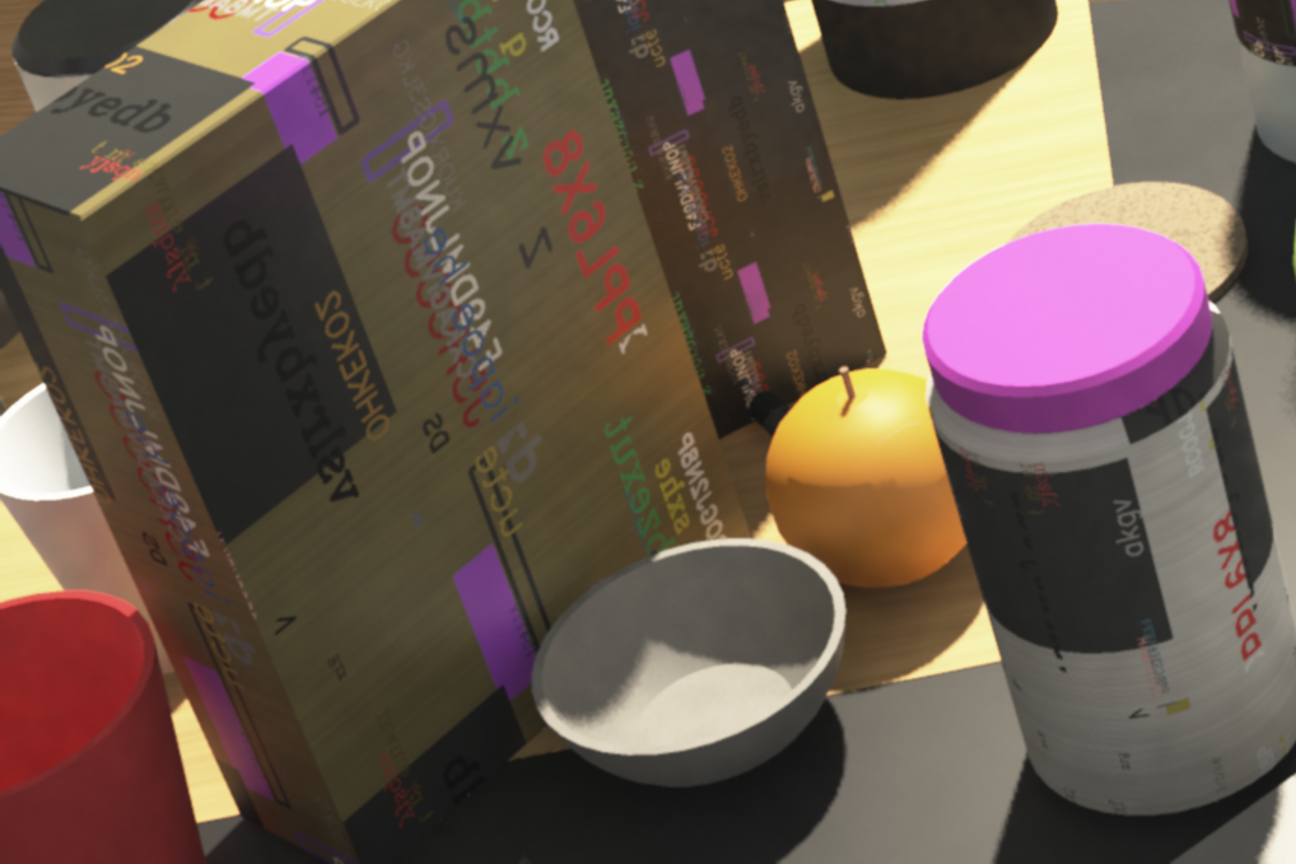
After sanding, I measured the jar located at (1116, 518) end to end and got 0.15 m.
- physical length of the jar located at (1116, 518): 0.15 m
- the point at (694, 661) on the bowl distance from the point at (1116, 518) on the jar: 0.189 m
